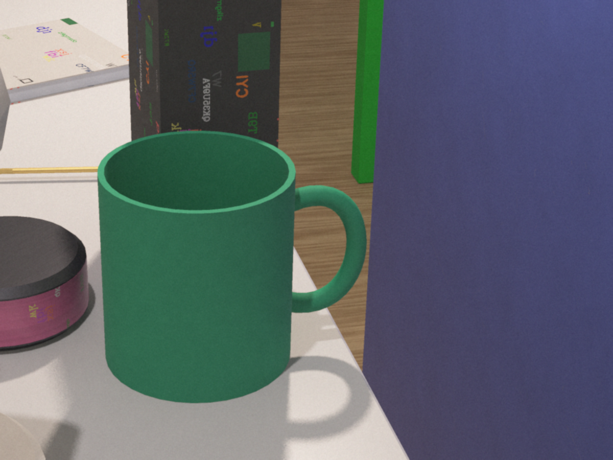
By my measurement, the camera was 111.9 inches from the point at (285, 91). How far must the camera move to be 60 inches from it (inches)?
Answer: That comes to 51.9 inches.
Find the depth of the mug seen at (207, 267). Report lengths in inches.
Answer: The depth is 23 inches.
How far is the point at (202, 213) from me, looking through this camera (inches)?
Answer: 22.5 inches.
